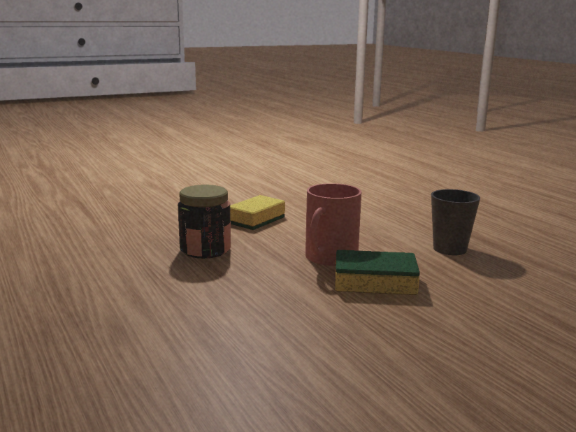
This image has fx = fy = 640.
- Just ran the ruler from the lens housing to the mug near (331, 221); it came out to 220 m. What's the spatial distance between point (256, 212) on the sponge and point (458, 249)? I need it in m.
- About 0.331 m, straight-line.
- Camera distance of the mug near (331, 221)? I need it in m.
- That 220 m doesn't fit this picture. I'd estimate 0.906 m.
